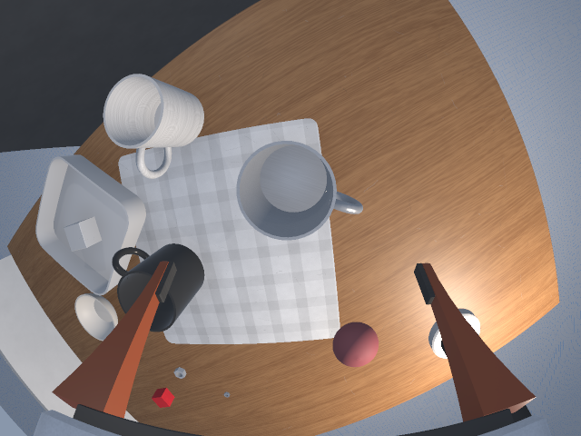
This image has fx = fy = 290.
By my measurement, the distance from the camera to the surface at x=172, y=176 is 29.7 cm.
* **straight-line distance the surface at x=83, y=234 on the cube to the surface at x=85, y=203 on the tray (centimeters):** 4.8
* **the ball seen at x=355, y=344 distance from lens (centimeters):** 27.7
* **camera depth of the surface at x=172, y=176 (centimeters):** 29.7
